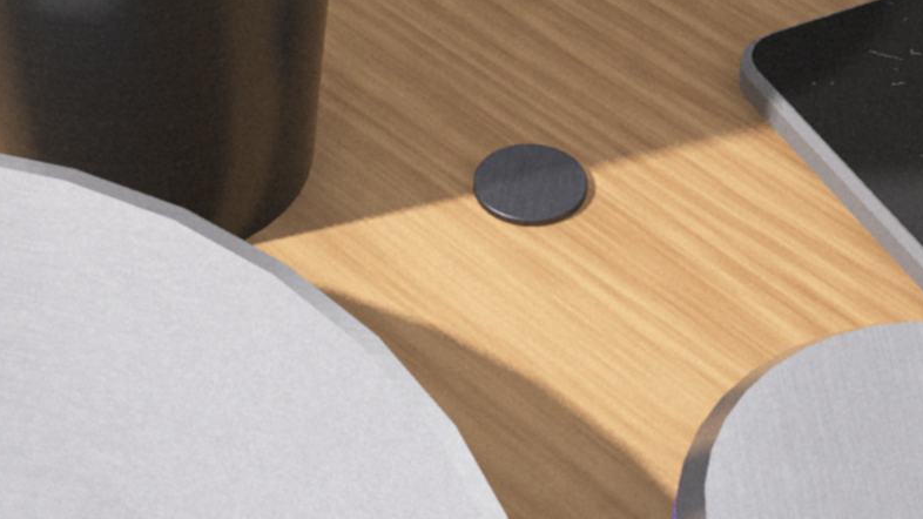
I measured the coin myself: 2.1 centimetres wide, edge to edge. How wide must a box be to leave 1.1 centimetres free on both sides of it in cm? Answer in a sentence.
That comes to 4.3 centimetres.
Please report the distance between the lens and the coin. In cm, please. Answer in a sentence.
The distance between the lens and the coin is 40 centimetres.
